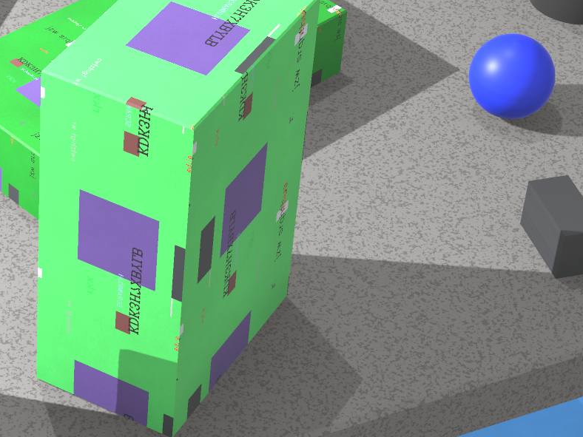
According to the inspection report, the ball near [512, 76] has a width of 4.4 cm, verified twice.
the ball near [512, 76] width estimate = 4.4 cm
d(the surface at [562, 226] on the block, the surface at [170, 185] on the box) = 25.3 cm
